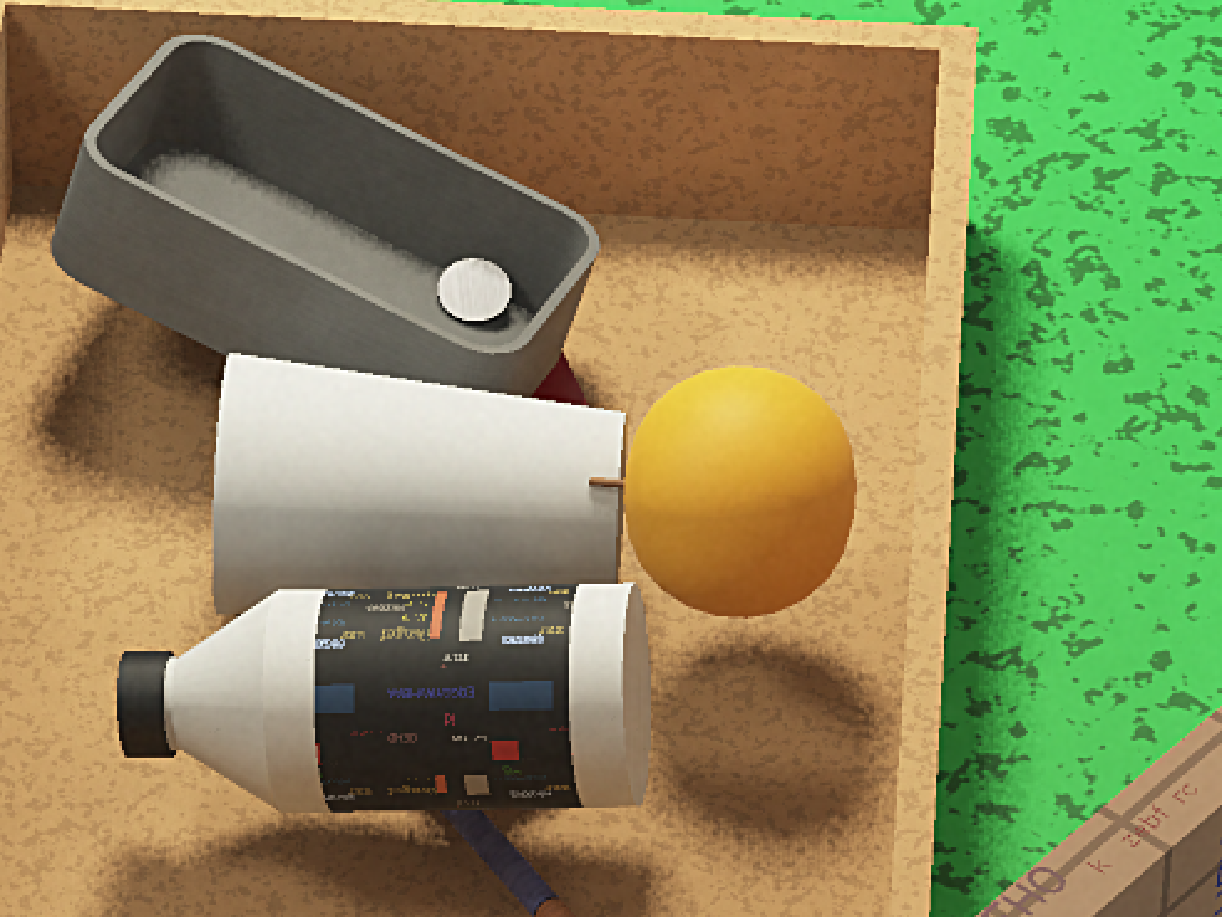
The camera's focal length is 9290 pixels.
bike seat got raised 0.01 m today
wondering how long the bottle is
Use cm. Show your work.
Distance: about 257.7 cm
Edges: (117, 704), (649, 694)
Apparent size = sqrt((649 - 117)^2 + (704 - 694)^2) = 532 px
Actual size = distance * apparent size / focal length = 257.7 * 532 / 9290 = 14.8 cm
